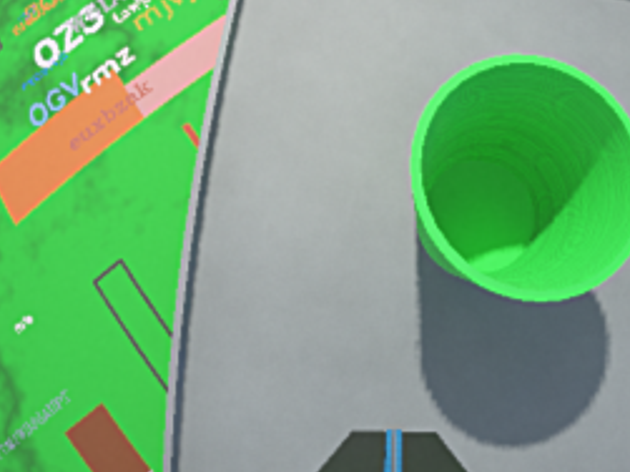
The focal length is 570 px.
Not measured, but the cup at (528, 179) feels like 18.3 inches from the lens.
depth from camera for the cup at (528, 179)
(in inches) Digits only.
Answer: 9.2
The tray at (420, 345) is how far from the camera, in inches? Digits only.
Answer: 9.3
